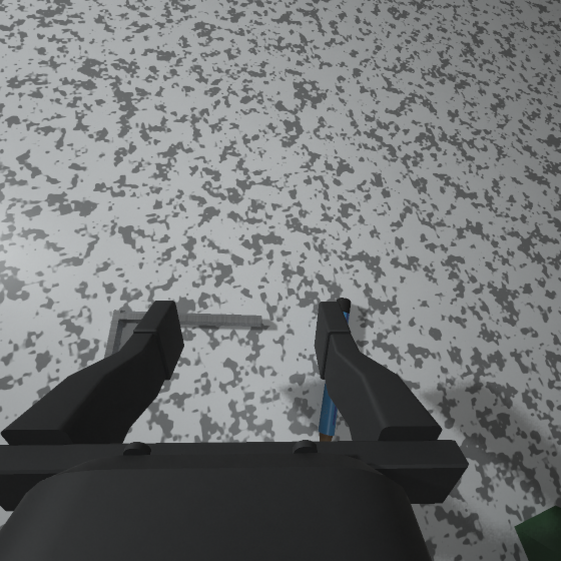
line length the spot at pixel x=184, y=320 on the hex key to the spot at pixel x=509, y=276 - 22.3 cm
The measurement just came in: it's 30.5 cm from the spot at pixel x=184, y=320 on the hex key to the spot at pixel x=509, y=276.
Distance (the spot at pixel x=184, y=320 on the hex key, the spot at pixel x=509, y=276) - 30.5 cm
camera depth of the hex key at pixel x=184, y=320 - 20 cm
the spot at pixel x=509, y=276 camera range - 25.6 cm
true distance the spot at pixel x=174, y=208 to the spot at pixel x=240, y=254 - 7.4 cm
